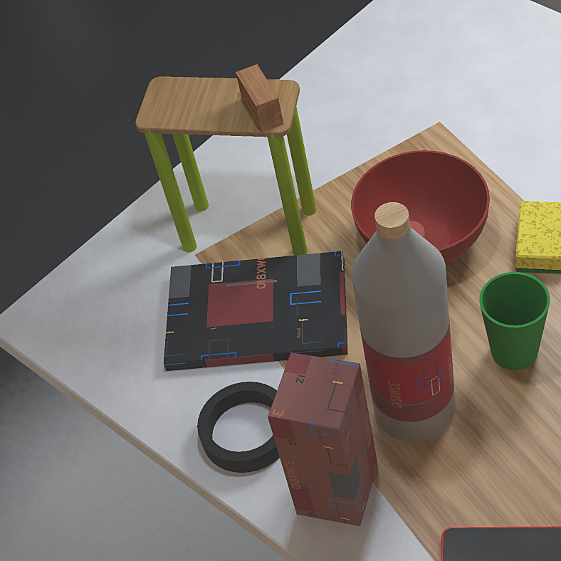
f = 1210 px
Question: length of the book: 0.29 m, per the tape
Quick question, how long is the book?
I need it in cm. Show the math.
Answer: Actual span ≈ 29.0 cm (given)
So the length is 29.0 cm.
